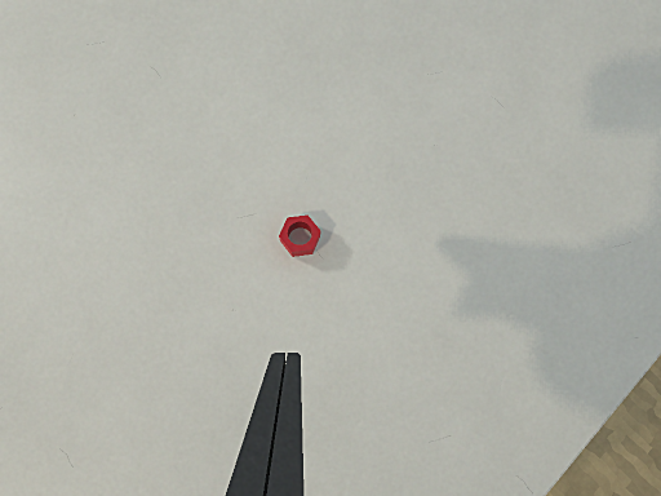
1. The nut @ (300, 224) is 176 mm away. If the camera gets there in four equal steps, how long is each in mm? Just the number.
44
